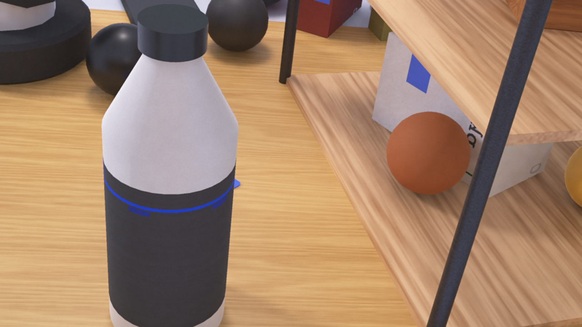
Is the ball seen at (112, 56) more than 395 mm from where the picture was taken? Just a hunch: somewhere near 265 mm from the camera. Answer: yes
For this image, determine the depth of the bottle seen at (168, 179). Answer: 328 mm
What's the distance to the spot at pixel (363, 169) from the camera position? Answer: 538 mm
